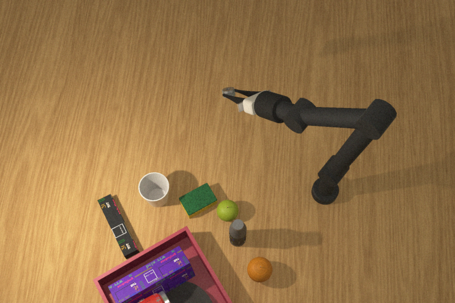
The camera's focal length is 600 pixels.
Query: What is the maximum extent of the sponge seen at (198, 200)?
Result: 0.3ft
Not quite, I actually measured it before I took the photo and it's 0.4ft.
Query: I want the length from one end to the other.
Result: 0.4ft
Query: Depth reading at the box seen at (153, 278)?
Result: 6.6ft
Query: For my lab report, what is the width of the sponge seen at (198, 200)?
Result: 0.3ft
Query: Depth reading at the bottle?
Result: 6.7ft
